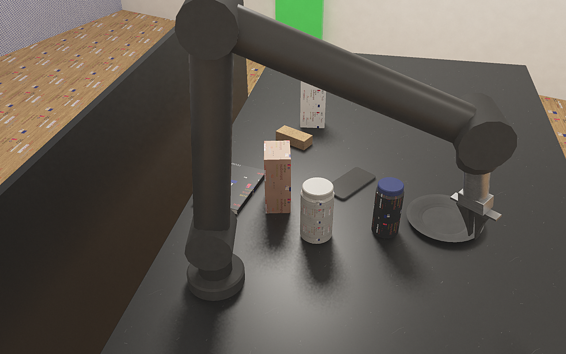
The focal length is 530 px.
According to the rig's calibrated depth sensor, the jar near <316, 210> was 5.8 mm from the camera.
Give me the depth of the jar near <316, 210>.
5.8 mm can't be right. It looks like about 1209 mm.

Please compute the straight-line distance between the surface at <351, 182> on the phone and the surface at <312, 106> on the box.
It comes to 345 mm.

